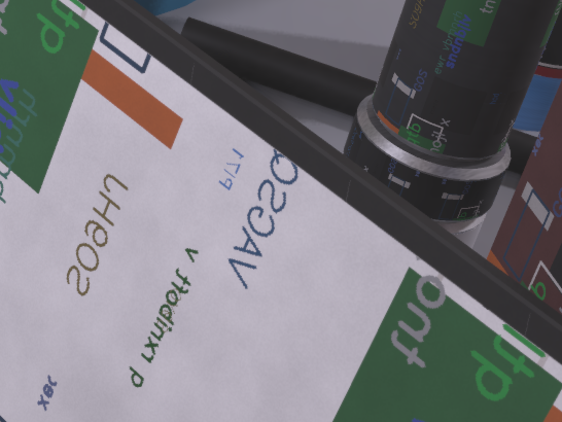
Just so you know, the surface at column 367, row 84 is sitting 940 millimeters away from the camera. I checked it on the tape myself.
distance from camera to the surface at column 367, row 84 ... 940 millimeters.
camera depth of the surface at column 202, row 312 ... 509 millimeters.
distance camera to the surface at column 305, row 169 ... 477 millimeters.
